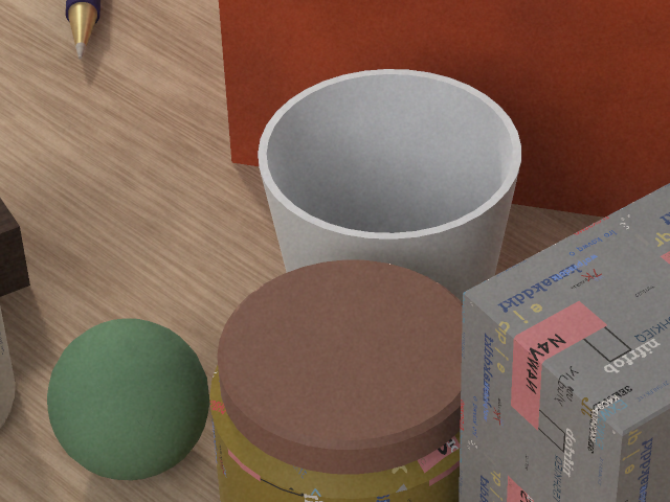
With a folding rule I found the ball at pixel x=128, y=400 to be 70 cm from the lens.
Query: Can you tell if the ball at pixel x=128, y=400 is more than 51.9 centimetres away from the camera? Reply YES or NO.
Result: YES
